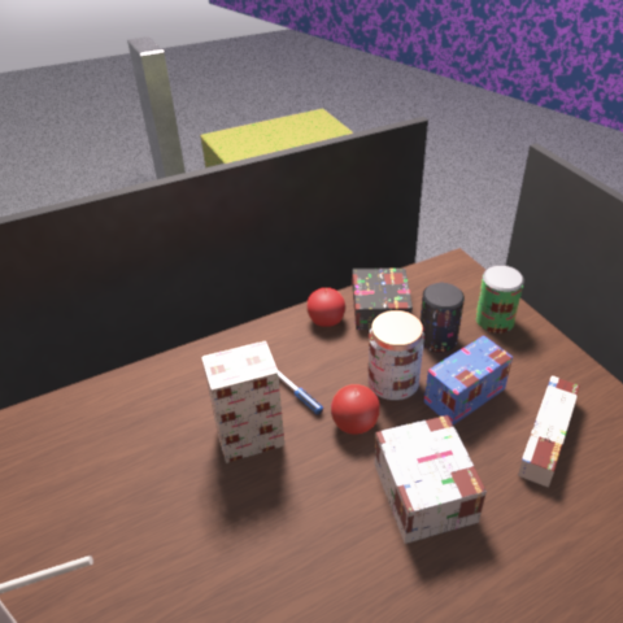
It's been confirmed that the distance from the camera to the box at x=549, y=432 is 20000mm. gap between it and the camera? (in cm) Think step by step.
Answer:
20000mm can't be right, so I'll go by the picture.
Actual span ≈ 4.6 cm
Edge pixels: (534, 426), (564, 436)
Span in the image = √((564 − 534)² + (436 − 426)²) = 32 px
Focal length ≈ 650 px
Depth = focal length × actual span ÷ span in the image = 650 × 4.6 ÷ 32 = 93.4 cm
